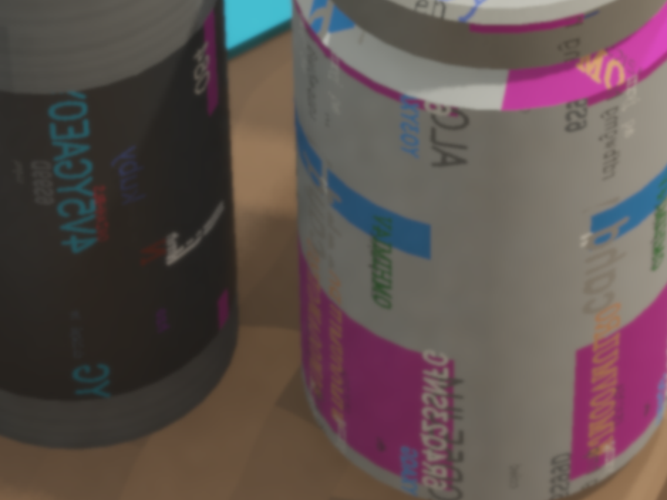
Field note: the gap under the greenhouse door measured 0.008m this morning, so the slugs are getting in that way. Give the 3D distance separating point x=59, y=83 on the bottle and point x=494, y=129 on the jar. ~0.081m
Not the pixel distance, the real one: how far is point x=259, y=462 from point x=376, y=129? ~0.108m
